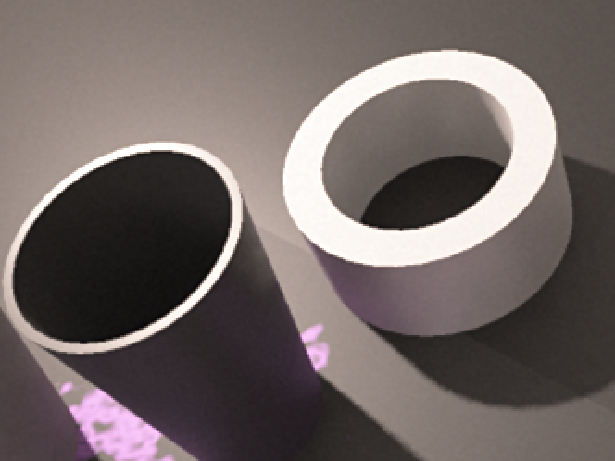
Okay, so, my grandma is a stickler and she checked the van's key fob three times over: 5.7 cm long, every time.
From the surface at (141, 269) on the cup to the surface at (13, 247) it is 5.3 cm.
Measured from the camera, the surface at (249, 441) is 36.6 cm away.
